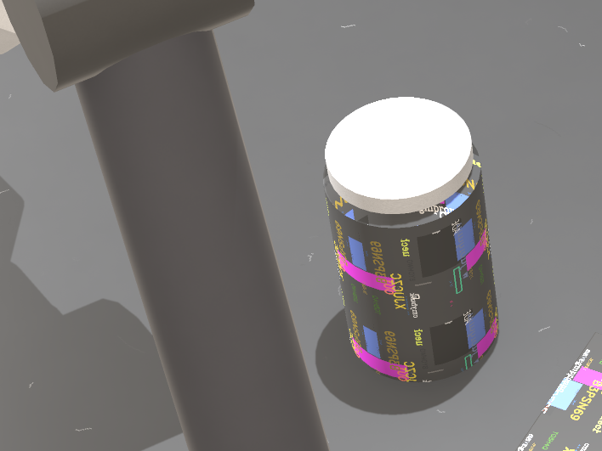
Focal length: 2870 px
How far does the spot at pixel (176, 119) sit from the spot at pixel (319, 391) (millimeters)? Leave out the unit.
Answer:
457
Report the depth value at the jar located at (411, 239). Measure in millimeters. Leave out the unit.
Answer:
1515
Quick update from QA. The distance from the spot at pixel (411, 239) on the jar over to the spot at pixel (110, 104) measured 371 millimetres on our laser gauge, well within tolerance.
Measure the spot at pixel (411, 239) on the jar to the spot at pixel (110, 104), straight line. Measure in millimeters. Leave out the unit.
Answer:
371
